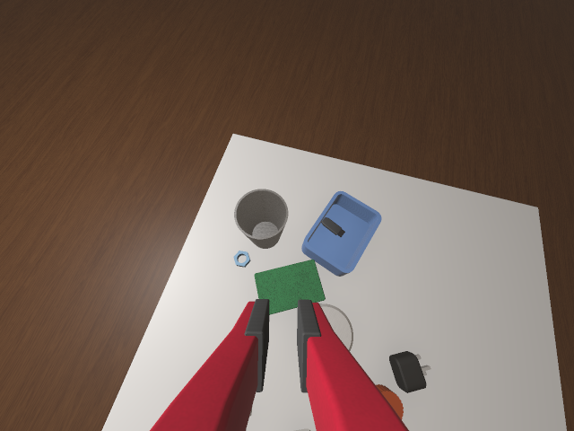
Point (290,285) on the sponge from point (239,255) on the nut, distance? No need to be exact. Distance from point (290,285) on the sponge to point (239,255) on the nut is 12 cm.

12 cm.

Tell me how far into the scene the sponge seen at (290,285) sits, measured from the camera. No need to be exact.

Approximately 41 cm.

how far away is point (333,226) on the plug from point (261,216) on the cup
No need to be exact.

Approximately 15 cm.

